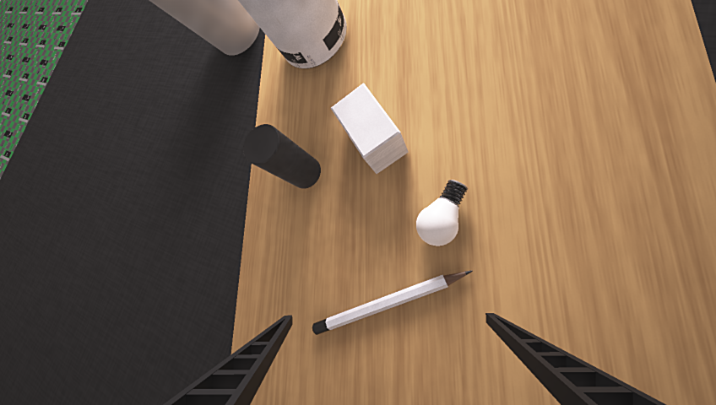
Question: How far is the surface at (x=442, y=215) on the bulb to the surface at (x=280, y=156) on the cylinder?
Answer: 109 millimeters.

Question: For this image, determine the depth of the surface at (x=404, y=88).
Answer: 226 millimeters.

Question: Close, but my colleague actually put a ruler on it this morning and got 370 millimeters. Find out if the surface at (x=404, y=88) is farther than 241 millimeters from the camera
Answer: Yes.

